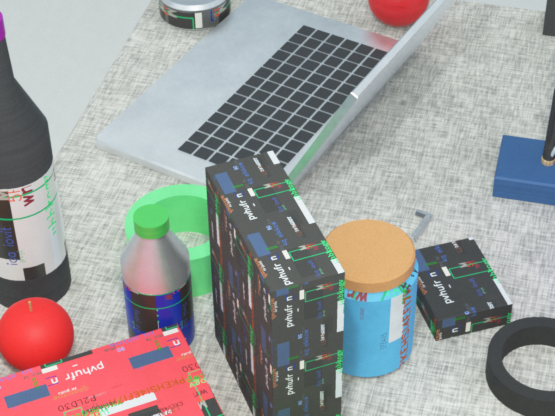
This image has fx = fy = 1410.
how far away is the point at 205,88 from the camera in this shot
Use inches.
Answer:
61.2 inches.
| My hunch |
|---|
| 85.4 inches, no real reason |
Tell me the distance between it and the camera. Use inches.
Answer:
61.2 inches.
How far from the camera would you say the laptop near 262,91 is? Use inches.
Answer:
60.9 inches.
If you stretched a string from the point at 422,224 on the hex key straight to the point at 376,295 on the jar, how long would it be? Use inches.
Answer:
8.9 inches.
